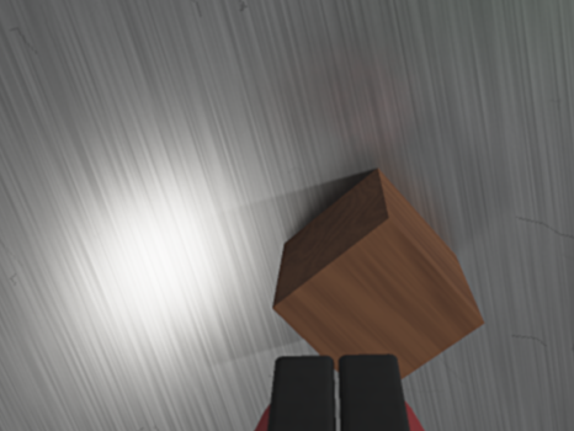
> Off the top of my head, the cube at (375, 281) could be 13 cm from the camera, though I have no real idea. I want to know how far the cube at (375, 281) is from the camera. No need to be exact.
15 cm.
